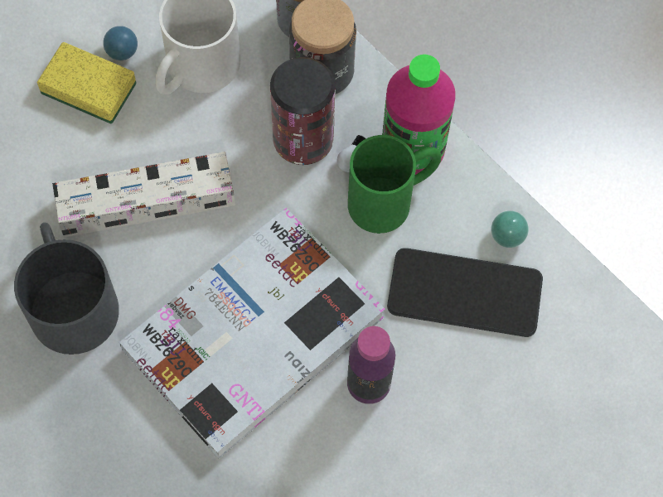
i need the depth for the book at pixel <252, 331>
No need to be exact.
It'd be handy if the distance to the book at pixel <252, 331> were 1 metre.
about 1.4 metres
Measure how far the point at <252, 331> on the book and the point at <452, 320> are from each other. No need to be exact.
about 0.2 metres
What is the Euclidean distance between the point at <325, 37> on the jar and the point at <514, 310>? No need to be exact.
about 0.3 metres
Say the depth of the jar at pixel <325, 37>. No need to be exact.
about 1.4 metres
